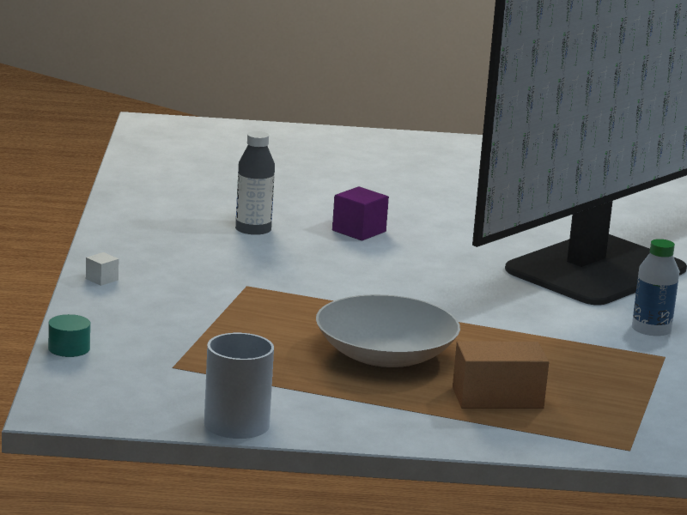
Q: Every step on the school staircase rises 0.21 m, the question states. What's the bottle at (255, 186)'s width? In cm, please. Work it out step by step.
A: Depth ~ 295.8 cm
Opposite edges: (238, 182), (273, 184)
Size in the image = sqrt((273 - 238)**2 + (184 - 182)**2) = 35 px
Focal length ~ 2130 px
Real size = depth * size in the image / focal length = 295.8 * 35 / 2130 = 4.9 cm
